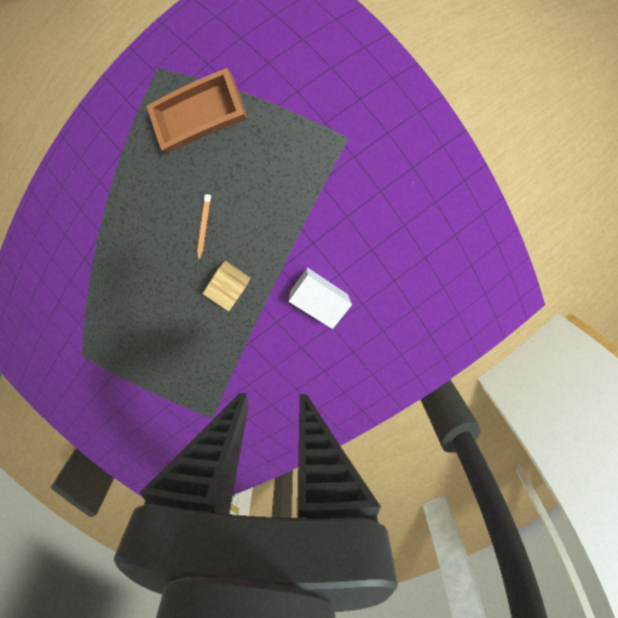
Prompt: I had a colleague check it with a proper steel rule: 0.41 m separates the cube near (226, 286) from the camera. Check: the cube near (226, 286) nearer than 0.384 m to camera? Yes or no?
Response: No.

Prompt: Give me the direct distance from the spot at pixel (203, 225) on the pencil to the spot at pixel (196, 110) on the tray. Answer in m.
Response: 0.171 m.

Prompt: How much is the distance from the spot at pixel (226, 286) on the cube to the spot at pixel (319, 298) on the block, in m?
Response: 0.13 m.

